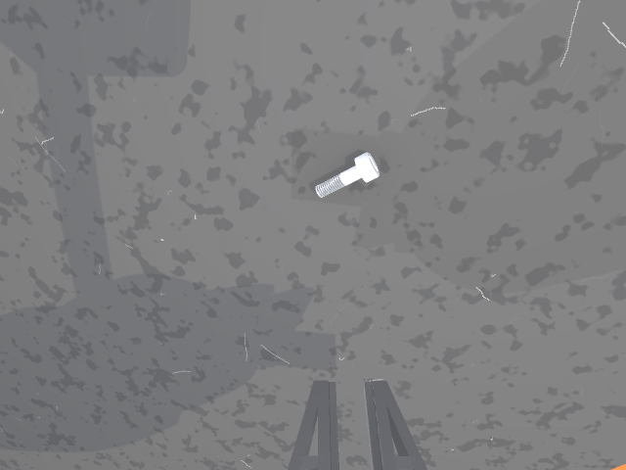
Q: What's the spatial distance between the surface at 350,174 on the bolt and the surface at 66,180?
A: approx. 12.1 cm
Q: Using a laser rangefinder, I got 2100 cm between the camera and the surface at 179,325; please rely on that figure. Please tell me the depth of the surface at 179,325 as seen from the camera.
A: 2100 cm can't be right. It looks like about 20.3 cm.
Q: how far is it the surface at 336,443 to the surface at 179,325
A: approx. 12 cm
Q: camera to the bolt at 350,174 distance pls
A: approx. 14.5 cm
